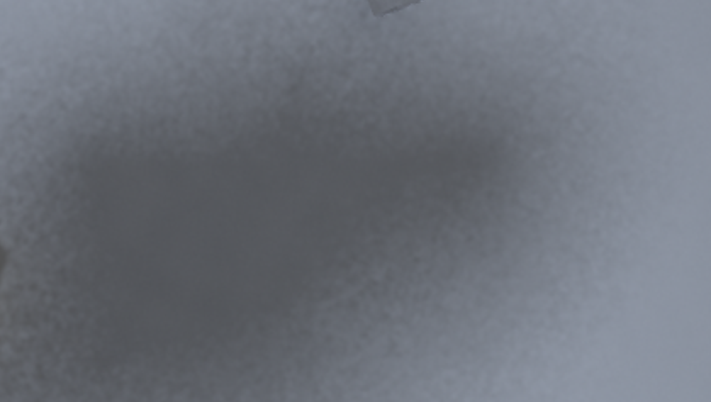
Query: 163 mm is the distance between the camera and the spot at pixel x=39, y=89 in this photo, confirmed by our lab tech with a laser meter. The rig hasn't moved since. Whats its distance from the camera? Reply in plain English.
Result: The camera sees the spot at pixel x=39, y=89 at a depth of 163 mm.
